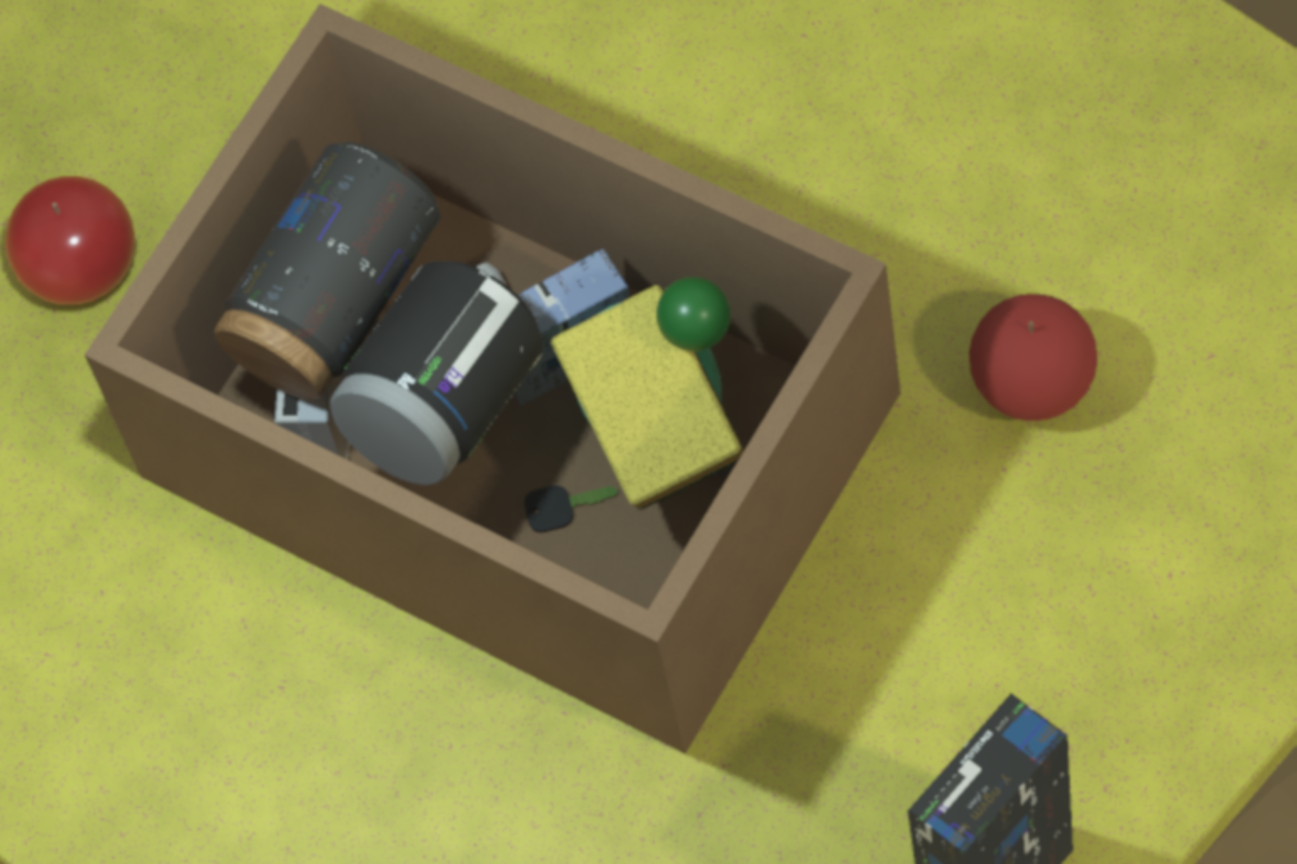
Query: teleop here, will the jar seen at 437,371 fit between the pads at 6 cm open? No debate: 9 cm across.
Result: No.
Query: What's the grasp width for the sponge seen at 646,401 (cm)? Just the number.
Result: 7
